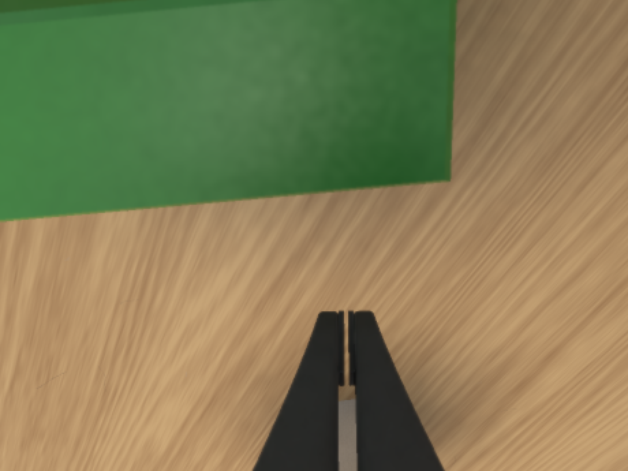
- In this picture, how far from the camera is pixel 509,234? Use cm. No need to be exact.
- 18 centimeters
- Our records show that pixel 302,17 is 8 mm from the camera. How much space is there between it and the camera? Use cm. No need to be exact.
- It looks closer to 8 centimeters, so I'd double-check that 8 mm.
